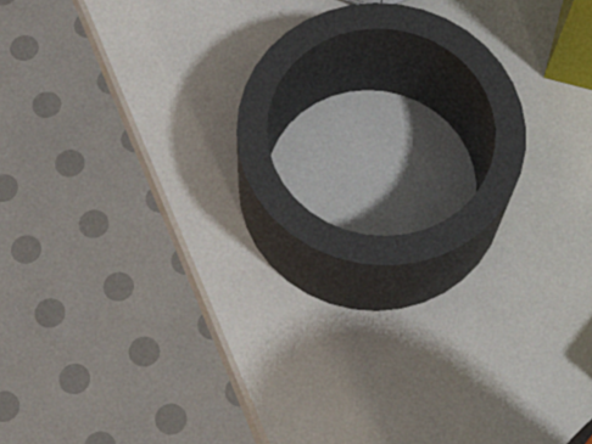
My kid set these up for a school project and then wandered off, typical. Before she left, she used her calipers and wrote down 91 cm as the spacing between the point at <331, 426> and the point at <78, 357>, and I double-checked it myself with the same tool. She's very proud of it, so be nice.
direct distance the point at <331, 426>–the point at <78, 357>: 91 cm
